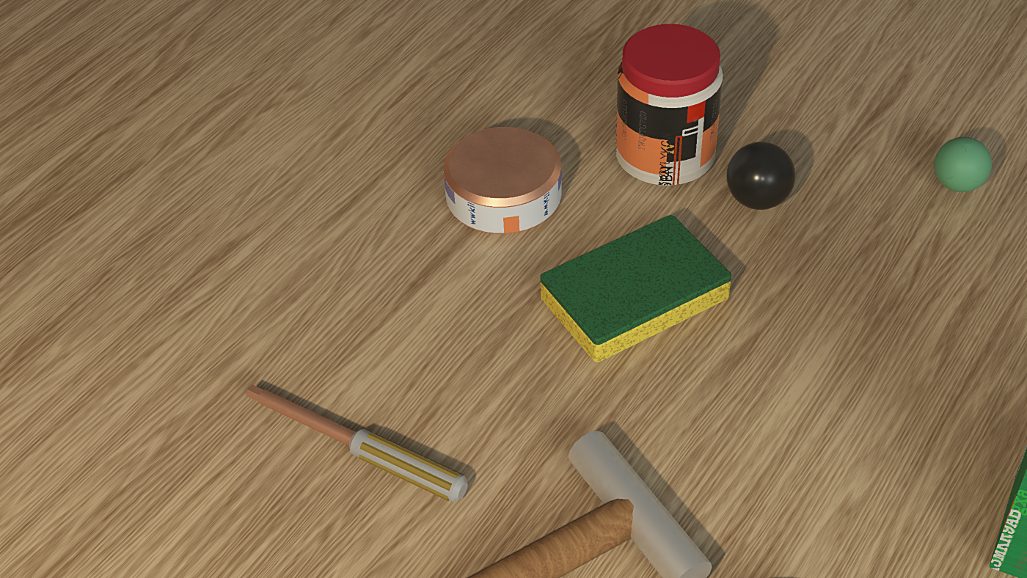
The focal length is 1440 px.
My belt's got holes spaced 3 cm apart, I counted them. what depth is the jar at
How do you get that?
Physical size ≈ 7.2 cm
Endpoints: (617, 102), (719, 107)
Size in pixels = √((719 − 617)² + (107 − 102)²) = 102 px
Distance = focal length × physical size ÷ size in pixels = 1440 × 7.2 ÷ 102 = 101.6 cm
